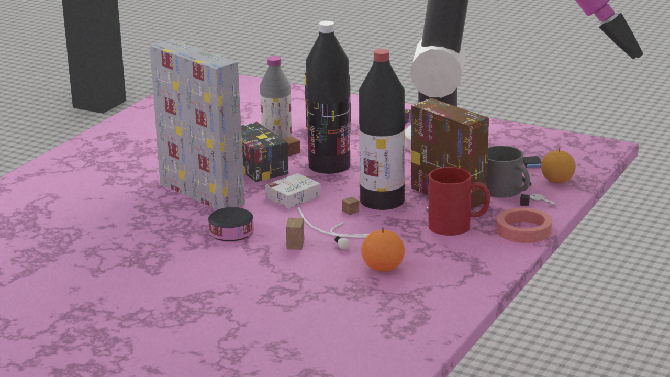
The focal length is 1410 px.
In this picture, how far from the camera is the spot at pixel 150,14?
6.67 metres
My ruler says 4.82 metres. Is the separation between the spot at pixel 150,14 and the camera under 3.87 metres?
nope
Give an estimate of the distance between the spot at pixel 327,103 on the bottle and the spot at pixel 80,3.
1.97 metres
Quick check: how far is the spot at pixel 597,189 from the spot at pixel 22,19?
3.16 metres
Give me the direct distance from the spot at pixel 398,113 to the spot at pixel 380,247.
0.23 metres
